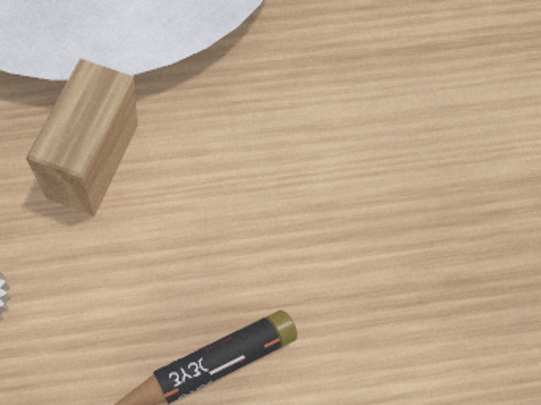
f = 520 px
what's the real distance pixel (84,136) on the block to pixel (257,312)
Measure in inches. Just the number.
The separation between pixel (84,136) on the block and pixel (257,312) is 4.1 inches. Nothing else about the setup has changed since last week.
4.1
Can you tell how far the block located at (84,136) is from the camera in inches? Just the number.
8
